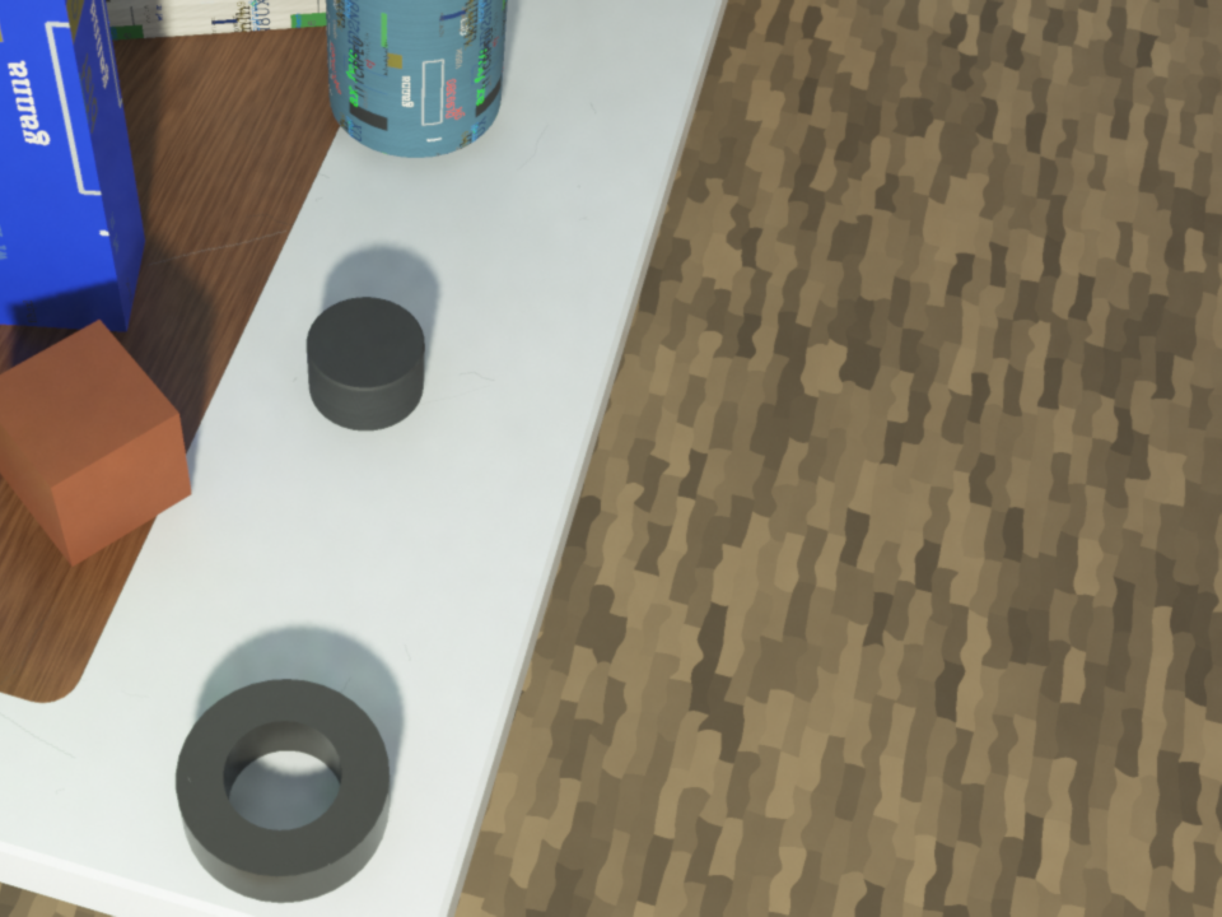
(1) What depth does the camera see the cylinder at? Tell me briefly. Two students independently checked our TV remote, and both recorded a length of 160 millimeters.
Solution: 585 millimeters, roughly.
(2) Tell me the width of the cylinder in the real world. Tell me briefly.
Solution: Somewhere near 36 millimeters.
